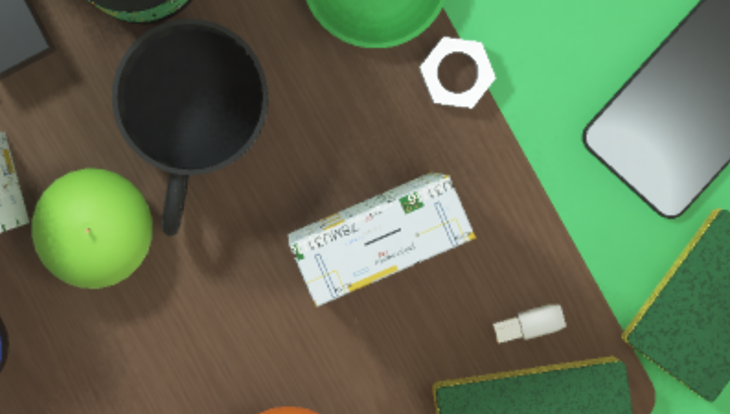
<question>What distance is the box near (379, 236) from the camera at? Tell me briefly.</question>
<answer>Around 1.44 metres.</answer>
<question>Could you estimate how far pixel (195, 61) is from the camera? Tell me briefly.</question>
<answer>It's roughly 1.6 metres from the lens.</answer>
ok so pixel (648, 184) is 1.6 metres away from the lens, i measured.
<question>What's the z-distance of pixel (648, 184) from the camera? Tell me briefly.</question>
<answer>The camera is 1.6 metres from pixel (648, 184).</answer>
